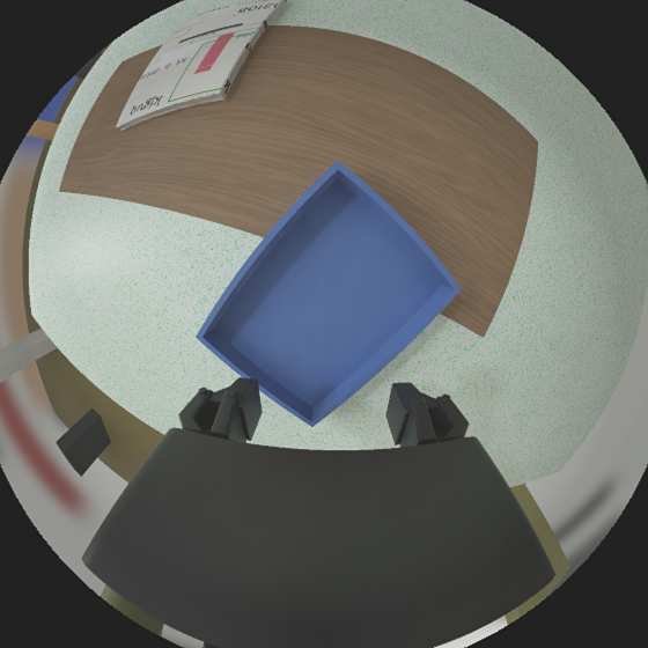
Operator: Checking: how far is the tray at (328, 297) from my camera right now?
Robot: 14.7 cm.
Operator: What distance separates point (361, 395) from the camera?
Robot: 17.6 cm.
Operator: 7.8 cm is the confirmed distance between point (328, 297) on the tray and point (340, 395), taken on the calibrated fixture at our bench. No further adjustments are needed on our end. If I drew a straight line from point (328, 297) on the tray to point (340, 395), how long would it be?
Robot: 7.8 cm.
